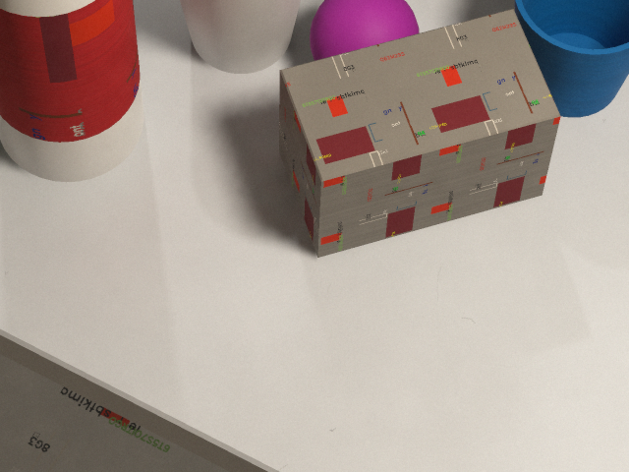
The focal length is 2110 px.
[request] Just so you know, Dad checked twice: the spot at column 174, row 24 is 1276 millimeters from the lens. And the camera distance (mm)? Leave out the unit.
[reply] 1276
